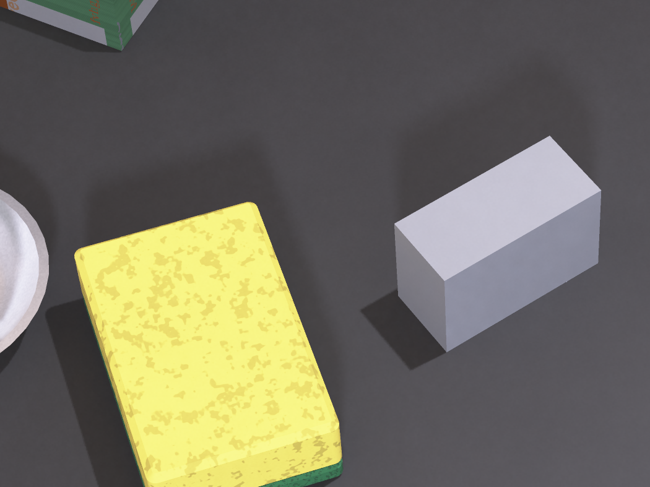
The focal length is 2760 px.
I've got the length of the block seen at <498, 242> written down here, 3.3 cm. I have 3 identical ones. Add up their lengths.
That would be 9.9 cm.

